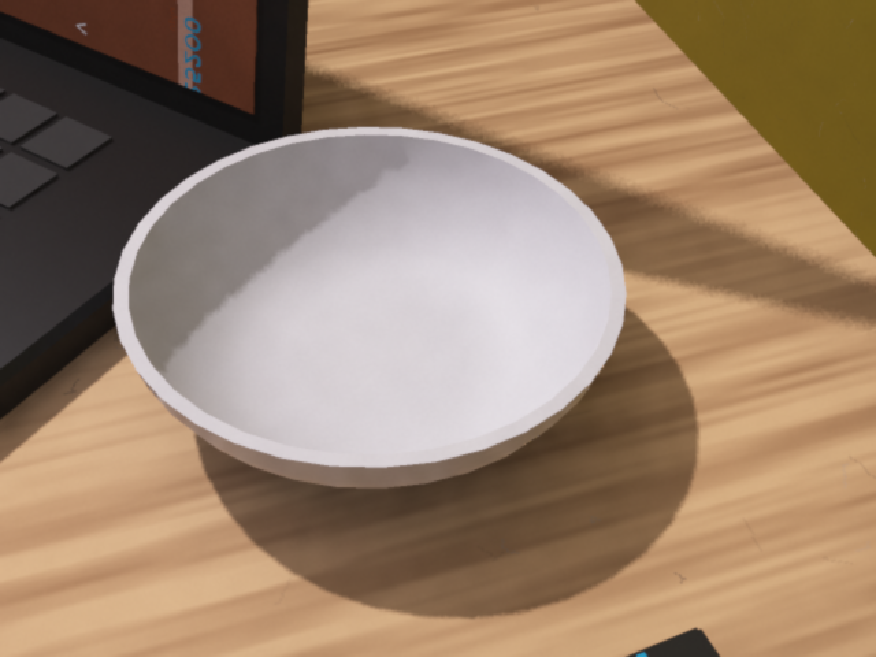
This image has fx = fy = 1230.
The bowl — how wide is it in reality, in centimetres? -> ~10 cm
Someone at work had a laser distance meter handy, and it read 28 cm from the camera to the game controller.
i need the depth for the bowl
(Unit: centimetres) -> ~28 cm
